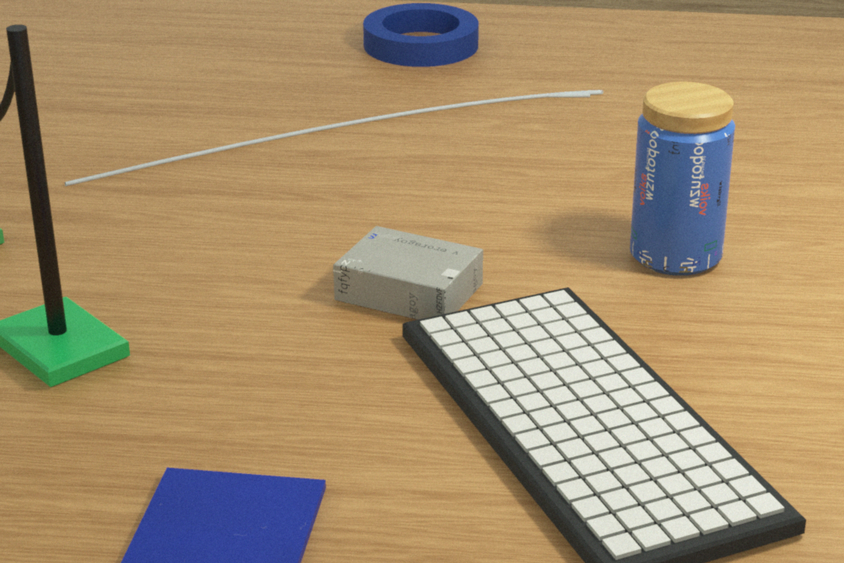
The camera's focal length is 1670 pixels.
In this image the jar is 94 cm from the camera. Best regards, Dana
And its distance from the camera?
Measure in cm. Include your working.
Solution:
Distance from the camera = 94.0 cm (as stated)
No estimate is needed, so the answer is 94.0 cm.
